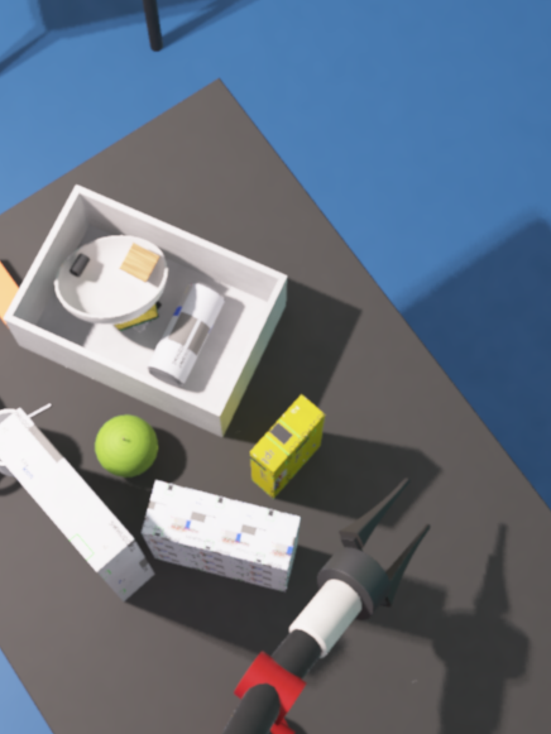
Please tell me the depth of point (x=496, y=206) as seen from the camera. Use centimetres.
284 centimeters
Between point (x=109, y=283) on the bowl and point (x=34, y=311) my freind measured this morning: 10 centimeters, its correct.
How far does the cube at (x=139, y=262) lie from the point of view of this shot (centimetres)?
172 centimeters
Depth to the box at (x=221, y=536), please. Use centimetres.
155 centimeters
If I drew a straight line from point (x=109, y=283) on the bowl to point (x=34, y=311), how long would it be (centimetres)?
10 centimeters
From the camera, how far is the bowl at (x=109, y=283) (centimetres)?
179 centimeters
